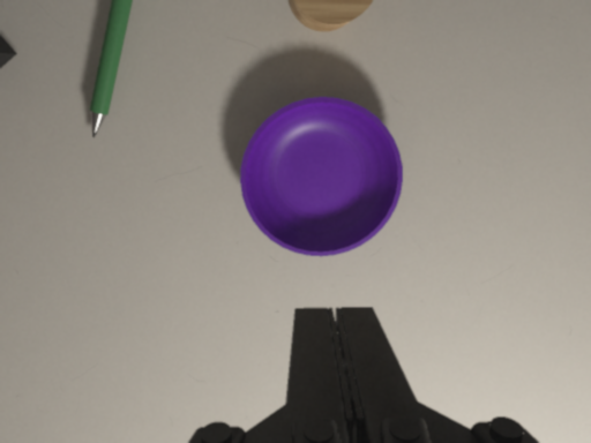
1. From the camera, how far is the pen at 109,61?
10.9 in
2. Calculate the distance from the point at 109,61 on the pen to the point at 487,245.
10.3 in
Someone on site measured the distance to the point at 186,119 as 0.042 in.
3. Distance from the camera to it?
Roughly 11.8 in. The 0.042 in figure must have the wrong number or unit.
